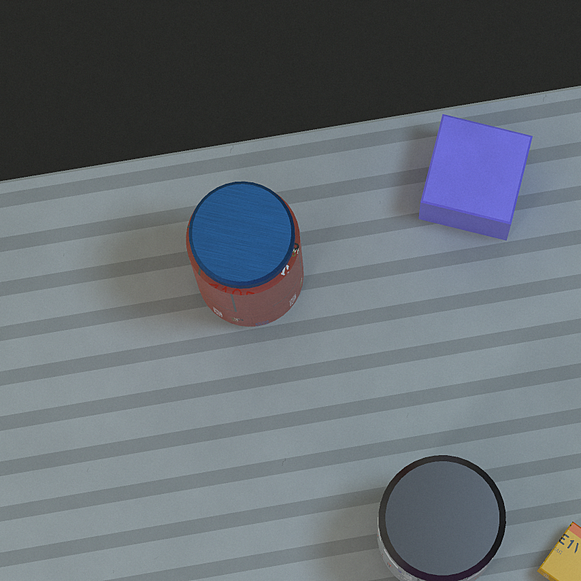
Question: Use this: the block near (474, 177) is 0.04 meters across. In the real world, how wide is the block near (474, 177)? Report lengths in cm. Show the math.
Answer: Actual span ≈ 4.0 cm (your figure)
So the width is 4.0 cm.
